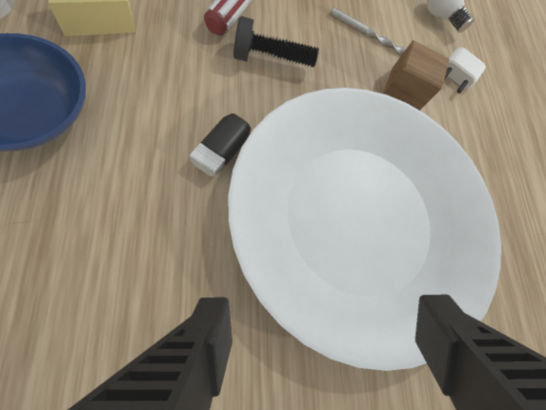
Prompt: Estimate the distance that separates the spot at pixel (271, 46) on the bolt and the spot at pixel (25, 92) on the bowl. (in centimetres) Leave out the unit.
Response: 17.3

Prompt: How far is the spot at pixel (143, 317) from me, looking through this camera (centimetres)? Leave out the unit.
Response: 19.1

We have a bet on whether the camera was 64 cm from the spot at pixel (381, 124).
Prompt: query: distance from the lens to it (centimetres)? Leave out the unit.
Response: 25.3

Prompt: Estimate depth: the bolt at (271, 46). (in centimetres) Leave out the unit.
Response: 25.2

